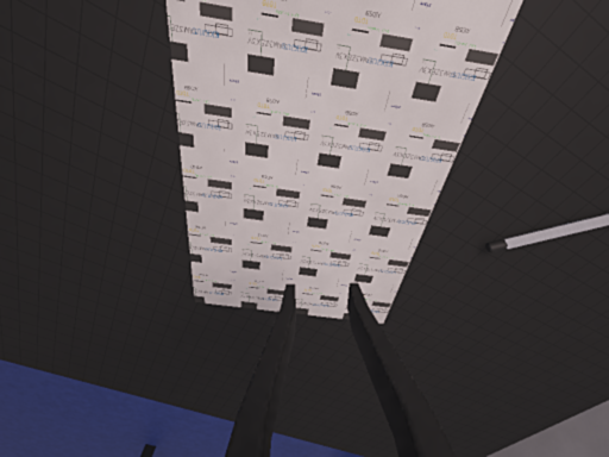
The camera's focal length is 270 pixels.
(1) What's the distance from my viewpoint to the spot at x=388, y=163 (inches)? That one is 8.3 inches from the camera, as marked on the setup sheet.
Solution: 8.3
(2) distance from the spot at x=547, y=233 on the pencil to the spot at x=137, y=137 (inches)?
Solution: 13.5
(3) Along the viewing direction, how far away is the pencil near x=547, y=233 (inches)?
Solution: 9.1
